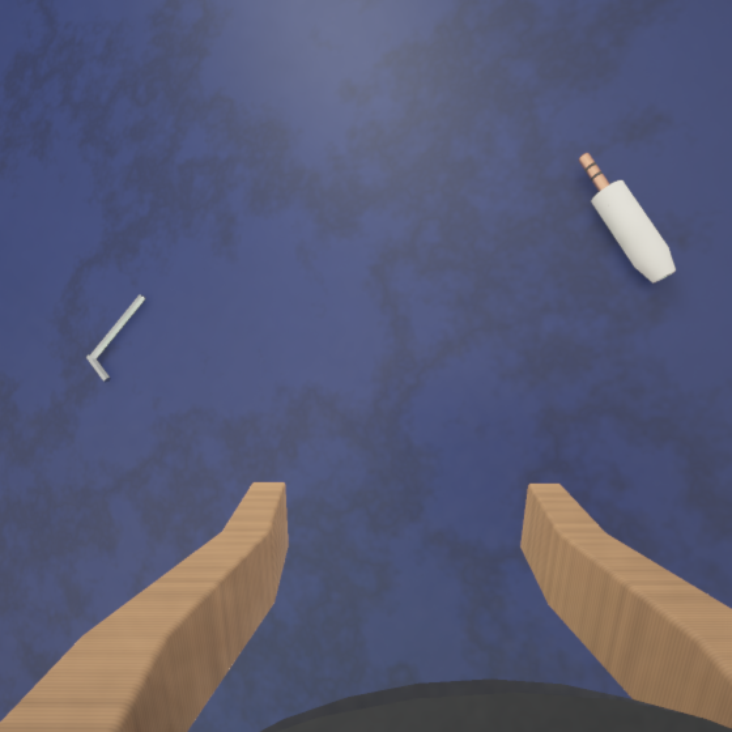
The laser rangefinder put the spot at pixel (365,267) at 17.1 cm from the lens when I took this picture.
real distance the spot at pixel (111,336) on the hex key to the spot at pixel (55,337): 3.5 cm.
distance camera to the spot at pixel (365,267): 17.1 cm.
